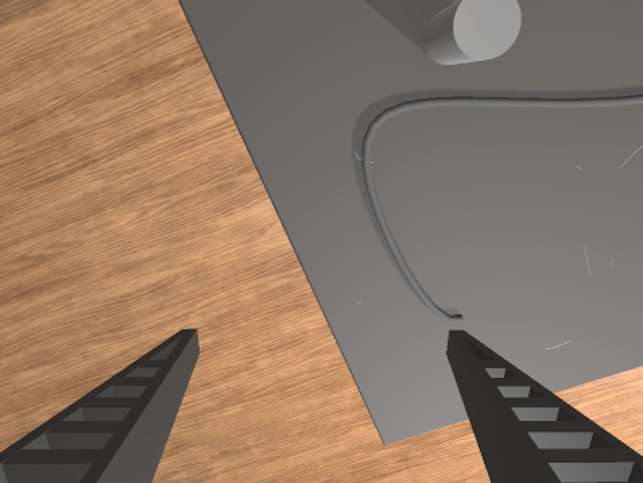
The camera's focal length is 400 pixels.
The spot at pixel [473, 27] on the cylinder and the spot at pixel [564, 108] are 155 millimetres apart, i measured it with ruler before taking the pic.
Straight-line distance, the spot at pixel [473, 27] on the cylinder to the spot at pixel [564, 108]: 155 millimetres.
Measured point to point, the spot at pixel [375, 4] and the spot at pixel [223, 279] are 1053 millimetres apart.
